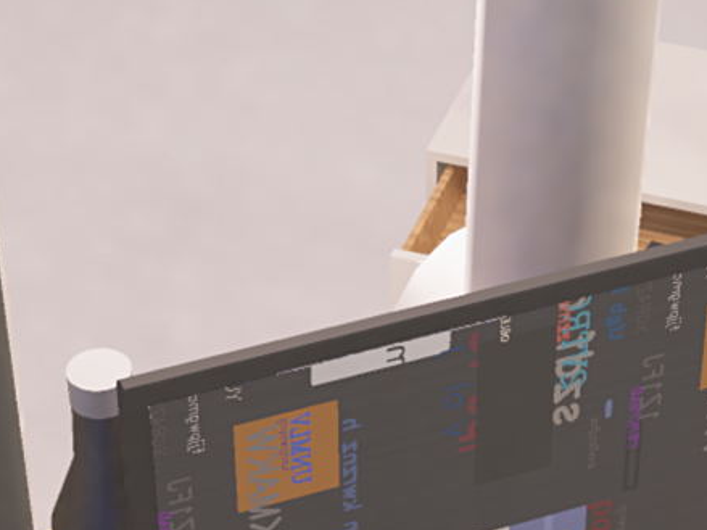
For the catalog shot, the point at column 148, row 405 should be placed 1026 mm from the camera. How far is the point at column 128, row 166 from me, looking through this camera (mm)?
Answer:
3345
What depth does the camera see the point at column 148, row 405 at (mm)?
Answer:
905
